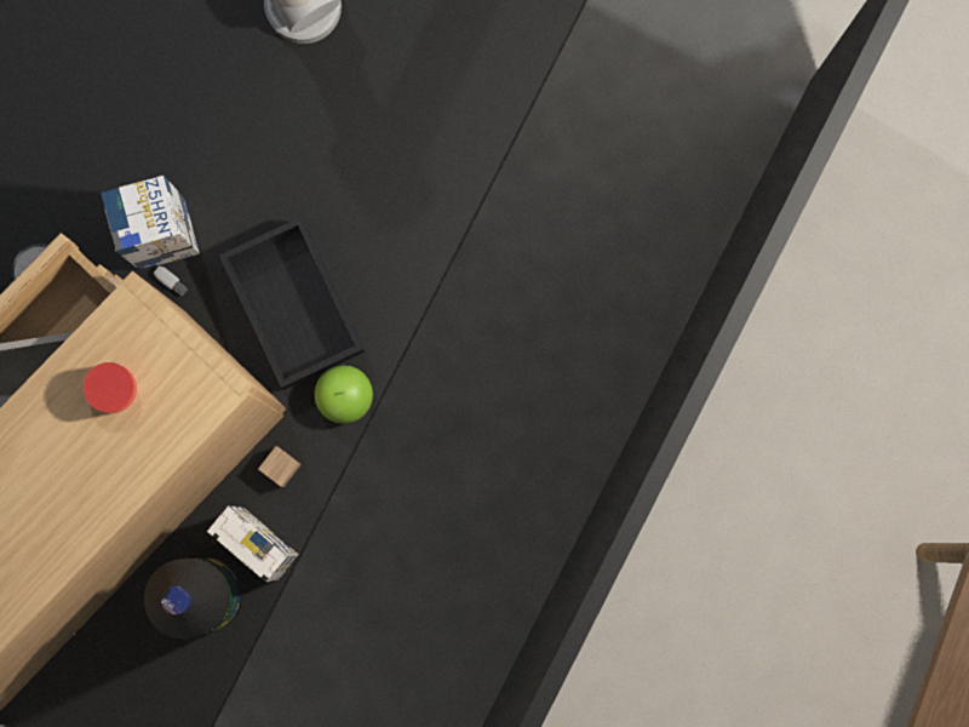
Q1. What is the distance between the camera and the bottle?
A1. I'd say 2.81 m.

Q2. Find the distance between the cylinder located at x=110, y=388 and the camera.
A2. 2.63 m or so.

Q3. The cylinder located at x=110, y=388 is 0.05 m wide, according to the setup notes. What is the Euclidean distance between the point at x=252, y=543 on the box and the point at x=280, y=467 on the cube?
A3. 0.17 m

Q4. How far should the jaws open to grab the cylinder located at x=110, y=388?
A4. 0.05 m wide.

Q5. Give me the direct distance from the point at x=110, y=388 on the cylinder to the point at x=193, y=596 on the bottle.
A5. 0.28 m

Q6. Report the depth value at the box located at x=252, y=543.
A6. 2.76 m.

